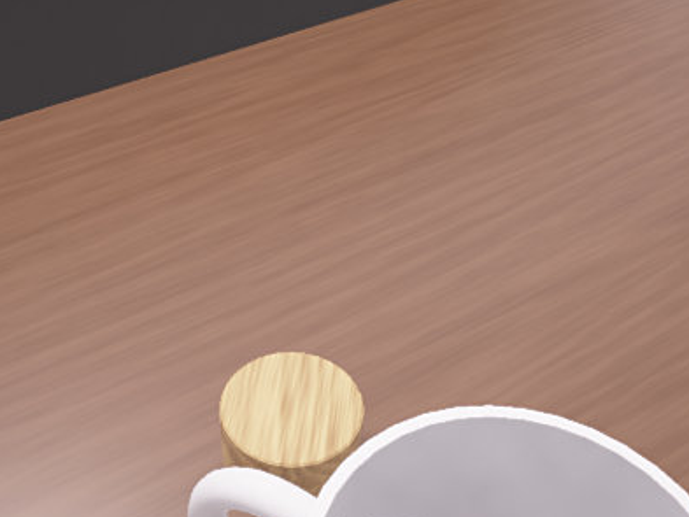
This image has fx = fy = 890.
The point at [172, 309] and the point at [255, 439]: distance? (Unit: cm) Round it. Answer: Close to 9 centimeters.
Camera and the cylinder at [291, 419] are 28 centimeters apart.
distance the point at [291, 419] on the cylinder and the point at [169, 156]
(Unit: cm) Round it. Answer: 18 centimeters
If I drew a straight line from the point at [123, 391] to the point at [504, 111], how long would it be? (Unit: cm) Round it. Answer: It comes to 25 centimeters.
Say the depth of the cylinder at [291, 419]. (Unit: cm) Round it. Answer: It's 28 centimeters, as stated.
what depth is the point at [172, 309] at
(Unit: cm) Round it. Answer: It's 35 centimeters away.
